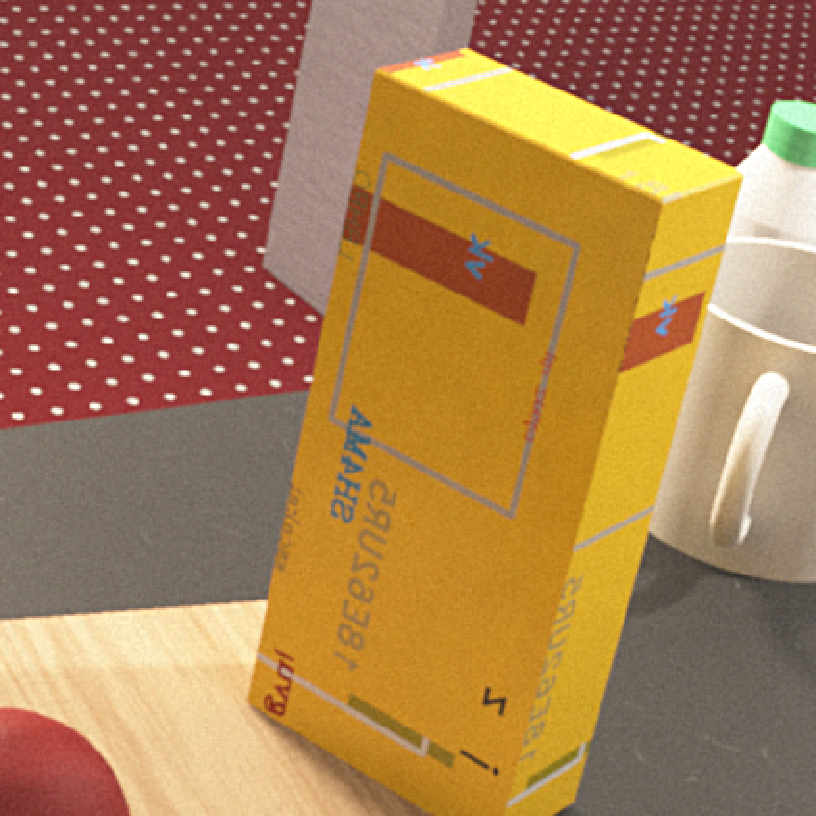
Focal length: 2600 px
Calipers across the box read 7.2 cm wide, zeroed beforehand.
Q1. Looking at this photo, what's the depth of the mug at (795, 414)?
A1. The depth is 63.6 cm.

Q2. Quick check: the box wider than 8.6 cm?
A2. nope

